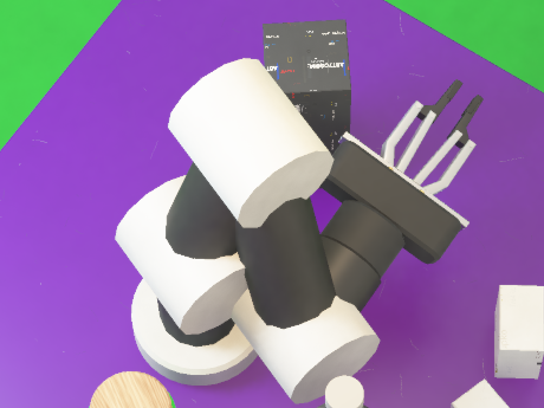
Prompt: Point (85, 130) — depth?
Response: Approximately 2.33 m.

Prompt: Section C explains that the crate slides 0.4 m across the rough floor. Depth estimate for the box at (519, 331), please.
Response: Approximately 2.16 m.

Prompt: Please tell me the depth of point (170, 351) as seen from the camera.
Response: Approximately 2.2 m.

